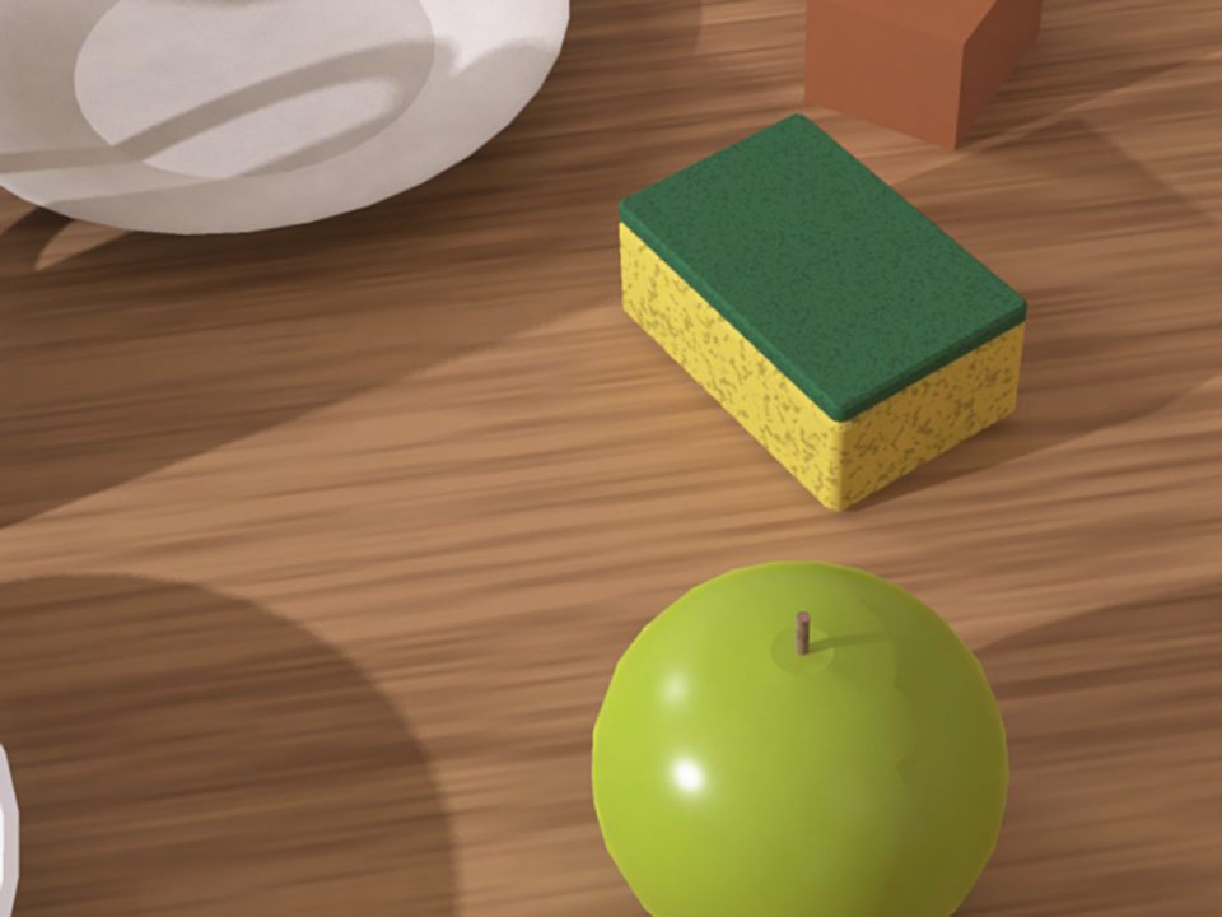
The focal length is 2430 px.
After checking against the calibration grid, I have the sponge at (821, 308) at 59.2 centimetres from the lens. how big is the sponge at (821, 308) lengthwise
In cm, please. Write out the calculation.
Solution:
Depth = 59.2 cm (from the question)
Endpoints: (684, 168), (963, 440)
Size in the image = sqrt((963 - 684)^2 + (440 - 168)^2) = 390 px
Real size = depth * size in the image / focal length = 59.2 * 390 / 2430 = 9.5 cm
